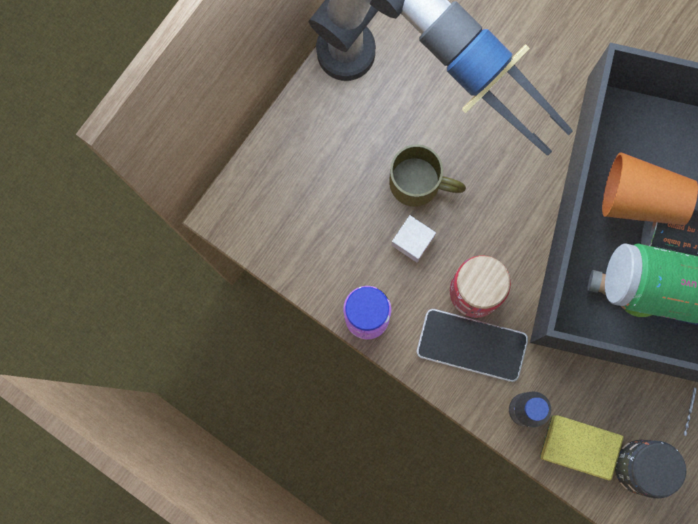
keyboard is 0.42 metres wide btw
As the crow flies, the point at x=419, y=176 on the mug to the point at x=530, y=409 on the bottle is 0.38 metres.
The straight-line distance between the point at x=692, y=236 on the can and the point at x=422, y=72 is 0.45 metres.
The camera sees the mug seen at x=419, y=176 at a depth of 1.83 metres.
